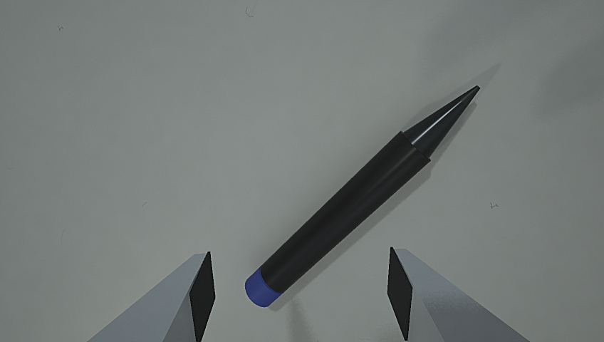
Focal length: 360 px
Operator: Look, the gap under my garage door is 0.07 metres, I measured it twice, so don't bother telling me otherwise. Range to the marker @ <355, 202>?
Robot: roughly 0.151 metres
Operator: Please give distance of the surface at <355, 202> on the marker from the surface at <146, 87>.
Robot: roughly 0.12 metres
